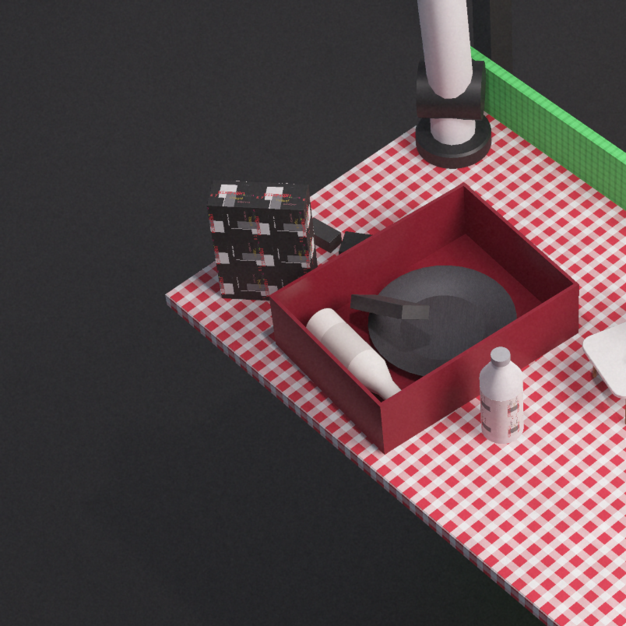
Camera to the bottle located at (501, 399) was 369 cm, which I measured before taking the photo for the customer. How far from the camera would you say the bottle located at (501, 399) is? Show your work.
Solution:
Distance from the camera = 369.0 cm (given)
Answer: 369.0 cm
